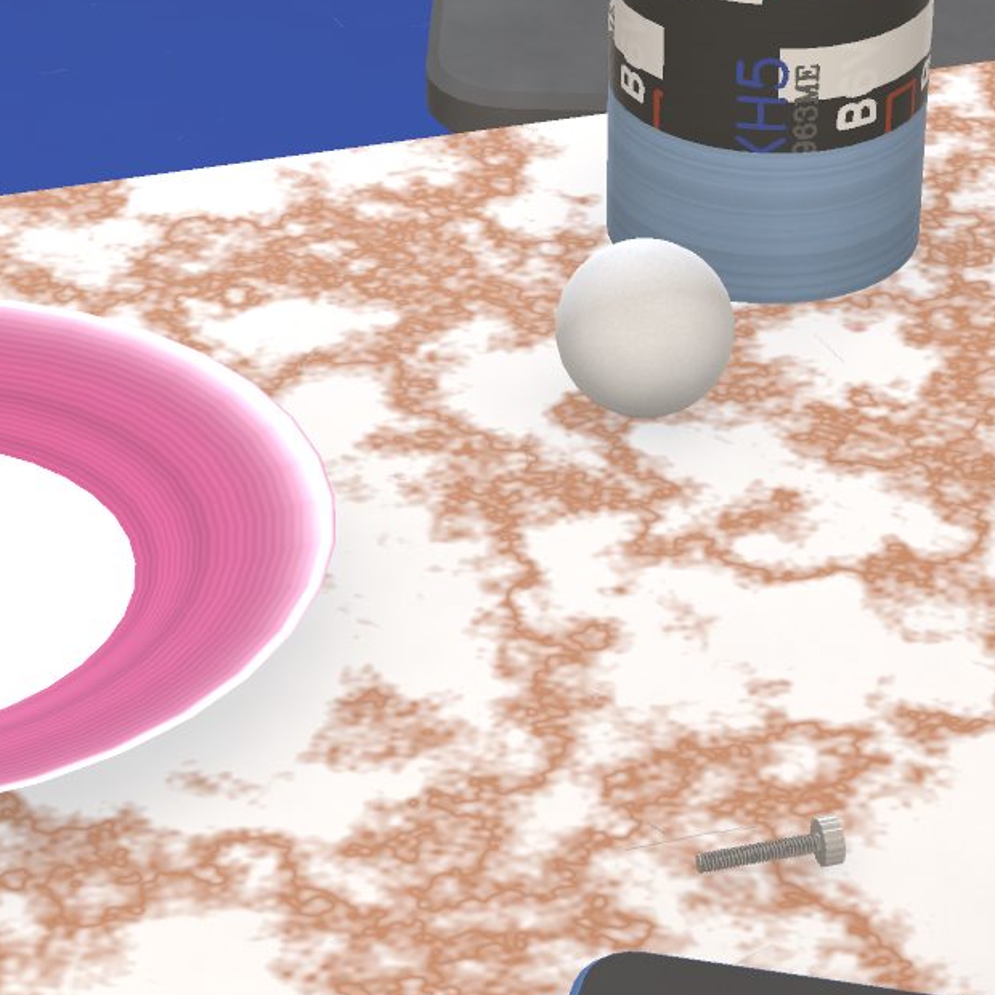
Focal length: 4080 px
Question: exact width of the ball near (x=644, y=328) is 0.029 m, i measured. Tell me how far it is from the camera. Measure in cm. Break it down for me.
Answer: Real span ≈ 2.9 cm, as given
Opposite edges: (582, 265), (708, 391)
Apparent span = sqrt((708 - 582)^2 + (391 - 265)^2) = 178 px
Distance = focal length * real span / apparent span = 4080 * 2.9 / 178 = 66.5 cm
